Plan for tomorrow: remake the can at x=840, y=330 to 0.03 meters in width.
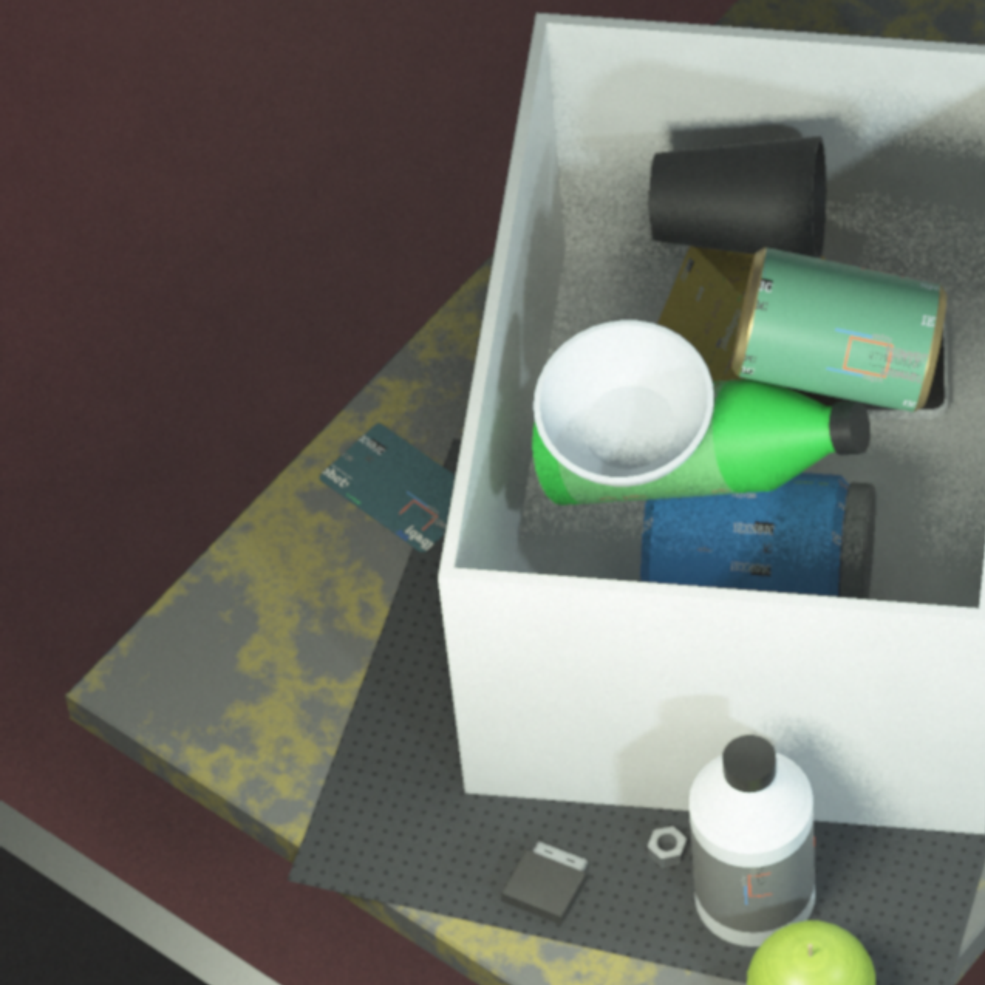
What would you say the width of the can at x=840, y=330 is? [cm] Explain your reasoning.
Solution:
Distance from the camera ≈ 301.8 cm
Endpoints: (827, 393), (853, 267)
Span in pixels = √((853 - 827)² + (393 - 267)²) = 129 px
Focal length ≈ 5390 px
Real span = distance from the camera × span in pixels / focal length = 301.8 × 129 / 5390 = 7.2 cm
